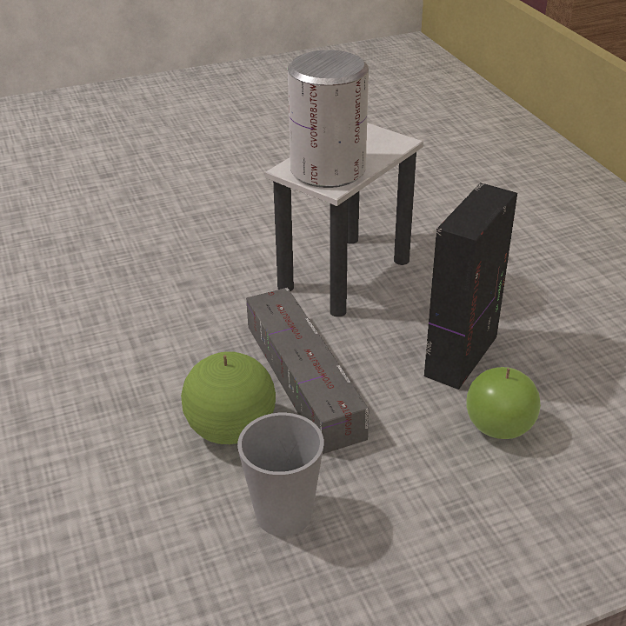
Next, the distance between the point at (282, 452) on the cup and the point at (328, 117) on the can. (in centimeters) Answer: 30.4
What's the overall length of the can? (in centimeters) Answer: 12.6
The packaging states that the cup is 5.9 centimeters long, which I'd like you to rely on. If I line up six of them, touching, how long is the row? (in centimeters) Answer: 35.4
